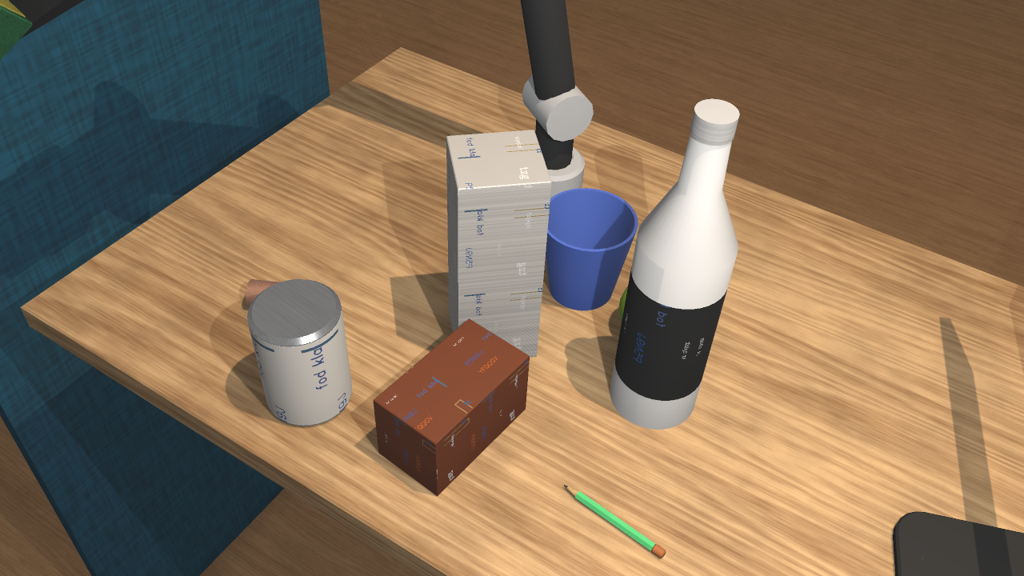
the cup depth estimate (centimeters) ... 91.8
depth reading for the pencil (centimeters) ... 73
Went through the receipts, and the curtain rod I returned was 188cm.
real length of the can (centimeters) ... 12.5
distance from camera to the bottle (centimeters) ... 68.1
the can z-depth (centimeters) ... 72.3
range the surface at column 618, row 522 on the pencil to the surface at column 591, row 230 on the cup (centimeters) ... 30.6
